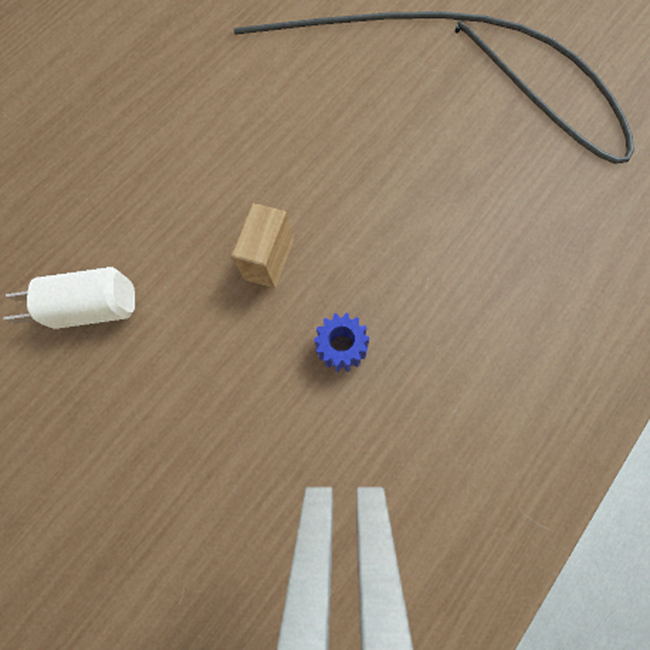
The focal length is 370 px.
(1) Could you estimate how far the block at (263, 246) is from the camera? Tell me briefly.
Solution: 18.6 cm.
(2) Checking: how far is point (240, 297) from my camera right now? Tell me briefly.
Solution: 20.9 cm from the camera.
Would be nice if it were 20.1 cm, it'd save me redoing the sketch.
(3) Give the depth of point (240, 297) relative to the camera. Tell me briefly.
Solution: About 20.9 cm.
